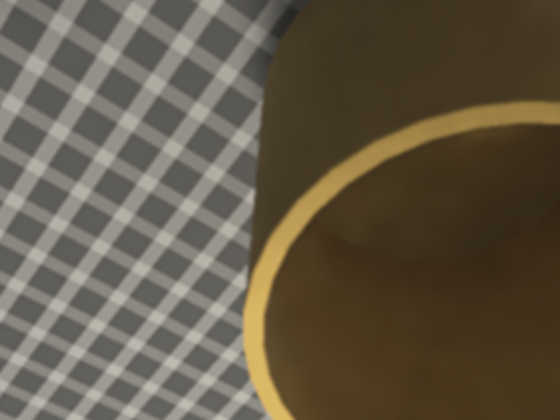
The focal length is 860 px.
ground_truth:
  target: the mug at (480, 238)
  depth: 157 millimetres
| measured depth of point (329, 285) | 142 millimetres |
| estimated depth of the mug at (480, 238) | 157 millimetres |
